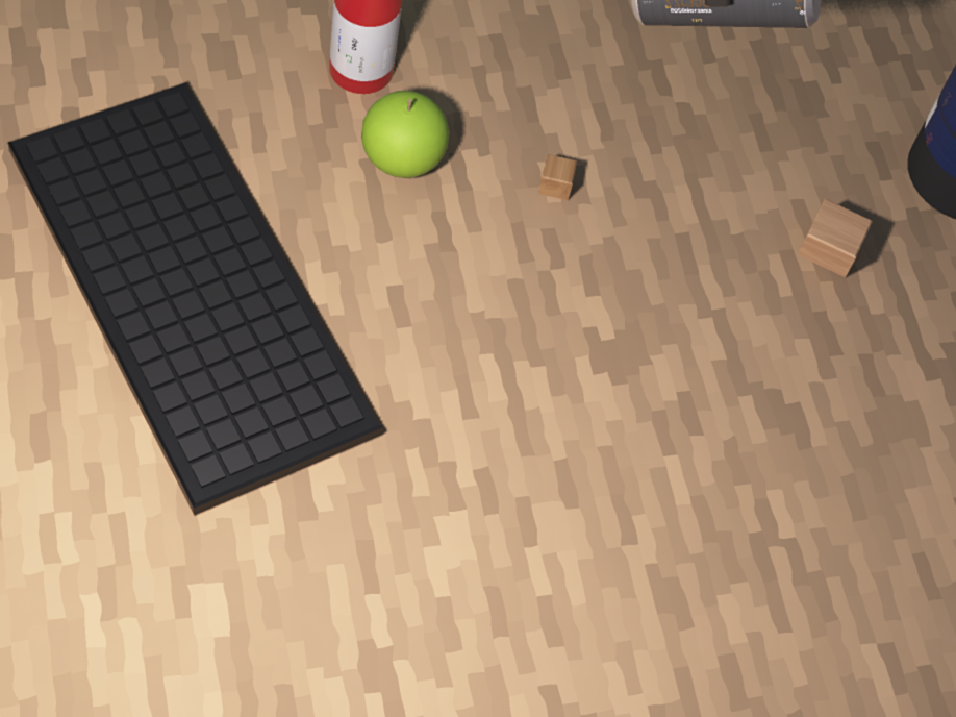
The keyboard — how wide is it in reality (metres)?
0.131
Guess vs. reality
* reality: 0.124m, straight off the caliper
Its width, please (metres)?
0.124
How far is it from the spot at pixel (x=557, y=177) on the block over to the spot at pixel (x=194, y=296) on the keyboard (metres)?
0.251
